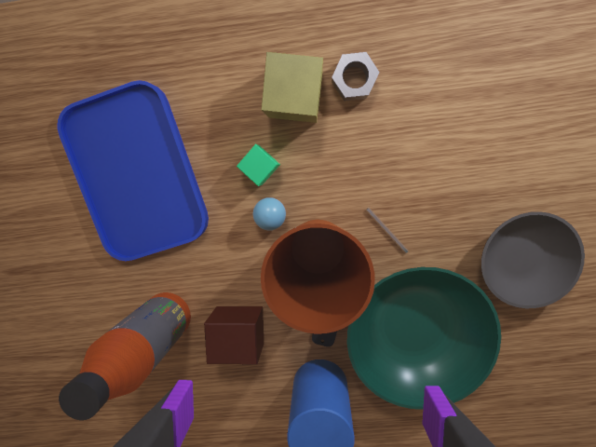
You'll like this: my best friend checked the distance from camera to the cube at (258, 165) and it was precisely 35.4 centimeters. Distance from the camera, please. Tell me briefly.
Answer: It's 35.4 centimeters away.
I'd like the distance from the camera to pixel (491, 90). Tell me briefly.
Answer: It's 35.9 centimeters away.
